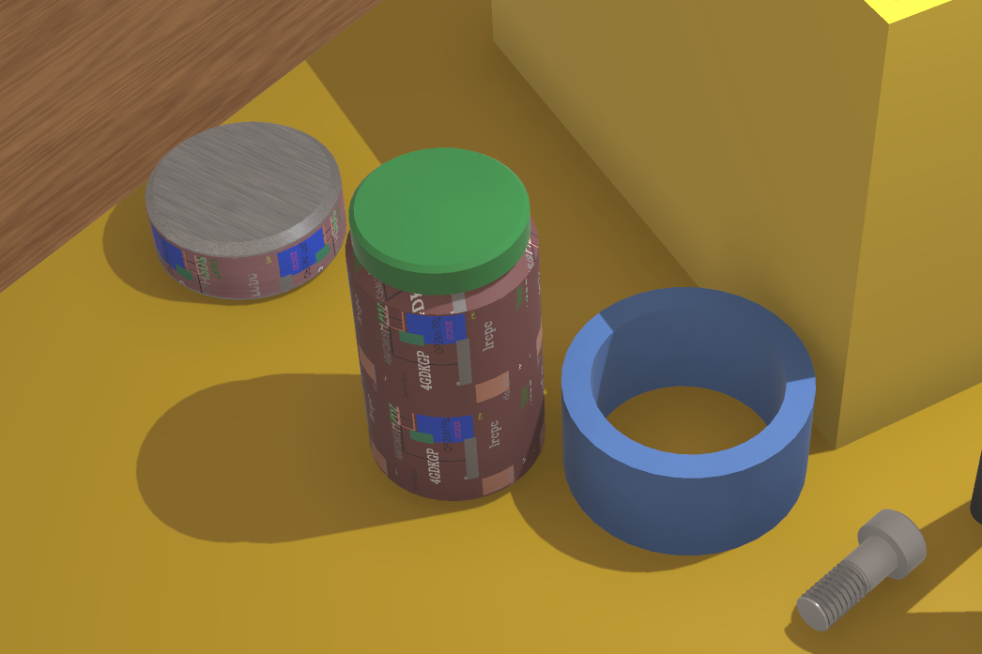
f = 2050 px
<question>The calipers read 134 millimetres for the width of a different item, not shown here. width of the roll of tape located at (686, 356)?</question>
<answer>95 millimetres</answer>
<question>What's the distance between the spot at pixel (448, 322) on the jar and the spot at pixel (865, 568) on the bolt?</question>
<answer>182 millimetres</answer>
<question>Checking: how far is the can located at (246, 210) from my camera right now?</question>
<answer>879 millimetres</answer>
